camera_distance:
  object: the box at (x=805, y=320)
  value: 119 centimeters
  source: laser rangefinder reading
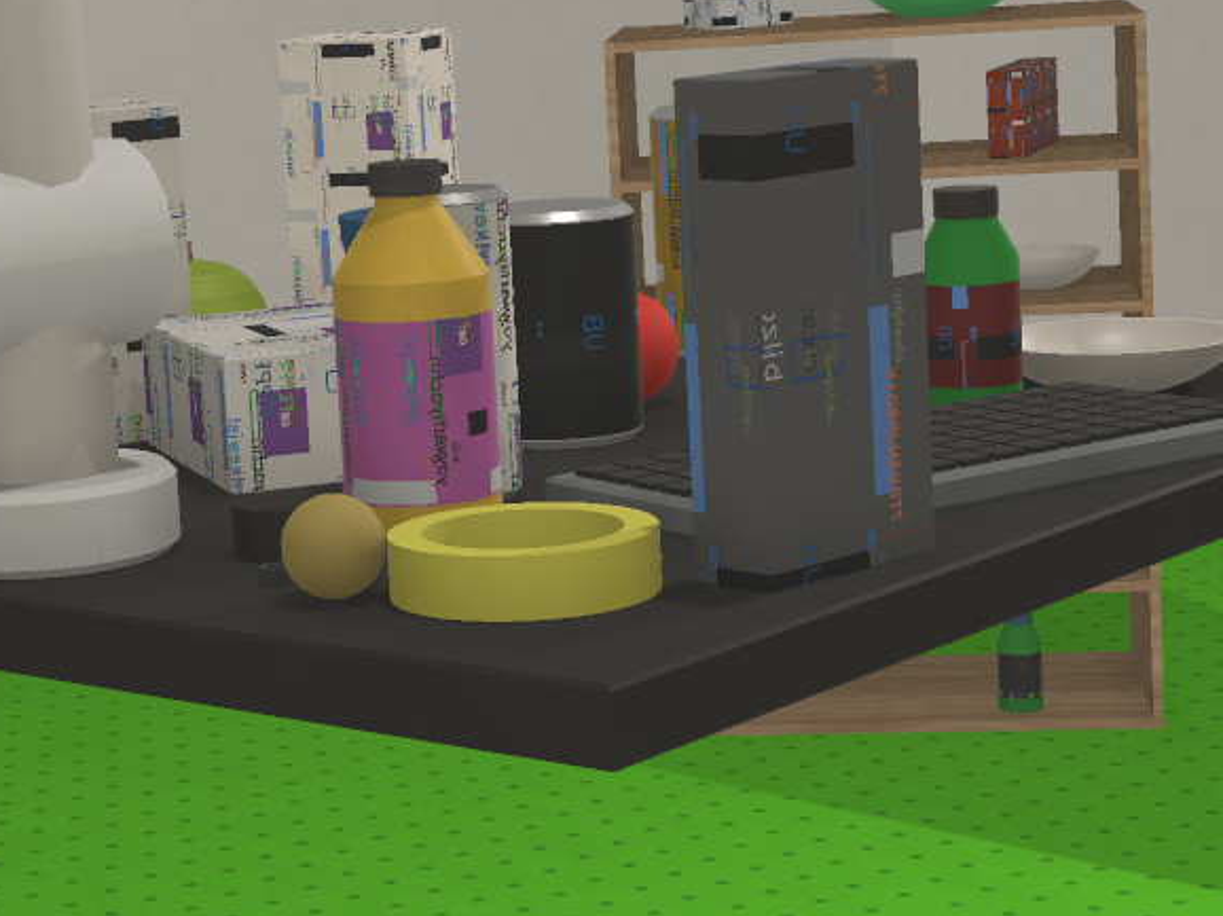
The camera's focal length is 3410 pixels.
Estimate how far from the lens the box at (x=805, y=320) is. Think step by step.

Distance from the camera = 119.0 cm, as given
No estimate is needed, so the answer is 119.0 cm.
